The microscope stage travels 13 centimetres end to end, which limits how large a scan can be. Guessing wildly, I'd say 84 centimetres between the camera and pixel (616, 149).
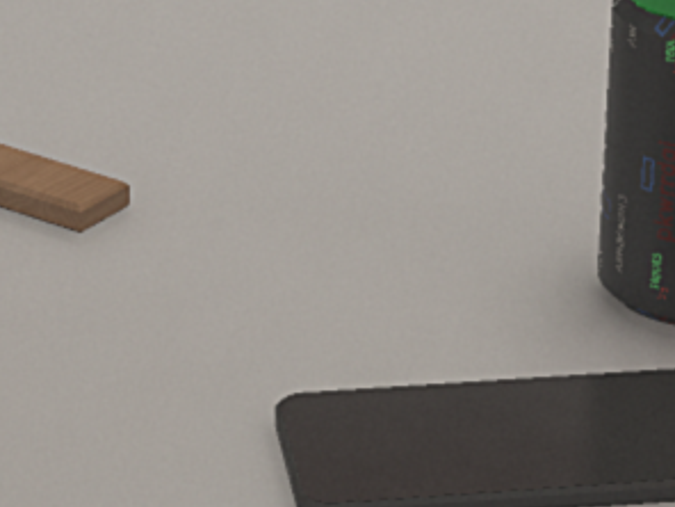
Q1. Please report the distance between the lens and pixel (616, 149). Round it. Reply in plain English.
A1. Roughly 100 centimetres from the viewpoint.

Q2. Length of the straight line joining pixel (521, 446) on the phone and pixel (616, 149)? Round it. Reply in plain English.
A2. Roughly 13 centimetres.

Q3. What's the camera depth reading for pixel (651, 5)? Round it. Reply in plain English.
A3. It's about 97 centimetres away.

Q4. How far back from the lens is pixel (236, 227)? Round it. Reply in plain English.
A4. The camera is 109 centimetres from pixel (236, 227).

